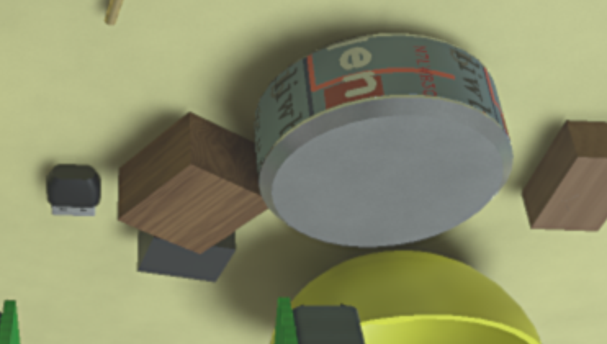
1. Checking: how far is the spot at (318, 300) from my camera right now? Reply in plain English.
The spot at (318, 300) sits 421 mm from the camera.
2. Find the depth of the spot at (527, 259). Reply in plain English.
The range from the camera to the spot at (527, 259) is 470 mm.
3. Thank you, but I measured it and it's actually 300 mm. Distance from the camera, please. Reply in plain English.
Relative to the camera, the spot at (527, 259) sits at a depth of 300 mm.
